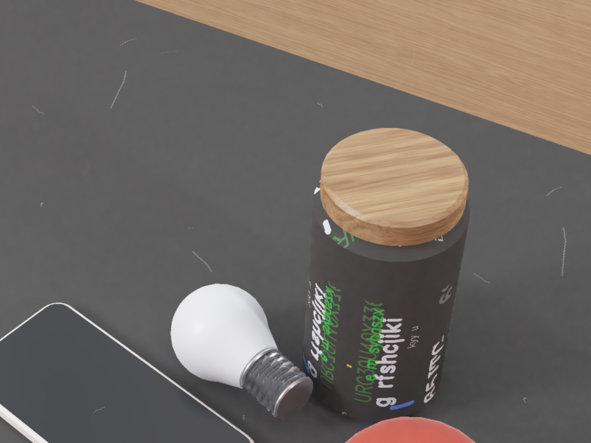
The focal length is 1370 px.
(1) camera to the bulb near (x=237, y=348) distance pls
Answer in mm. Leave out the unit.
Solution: 659
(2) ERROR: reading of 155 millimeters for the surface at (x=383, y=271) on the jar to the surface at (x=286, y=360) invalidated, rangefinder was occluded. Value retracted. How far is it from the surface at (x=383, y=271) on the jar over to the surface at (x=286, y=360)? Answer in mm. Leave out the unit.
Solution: 93
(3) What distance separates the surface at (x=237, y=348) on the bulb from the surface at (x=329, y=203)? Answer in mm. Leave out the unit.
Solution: 103
